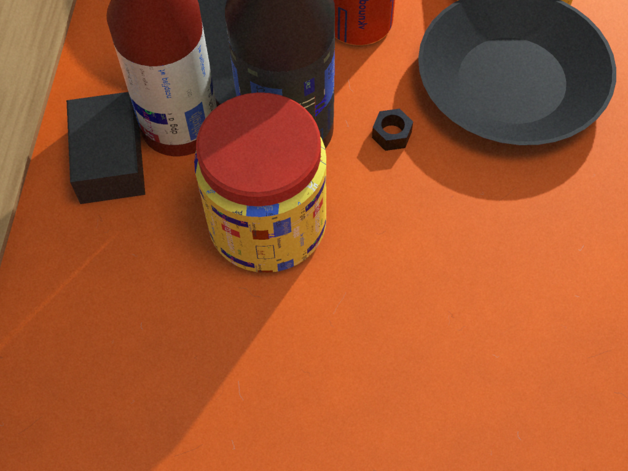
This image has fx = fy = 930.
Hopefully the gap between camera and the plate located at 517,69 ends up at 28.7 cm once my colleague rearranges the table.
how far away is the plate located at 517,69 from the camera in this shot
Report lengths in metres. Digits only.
0.698
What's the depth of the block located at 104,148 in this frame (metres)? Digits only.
0.635
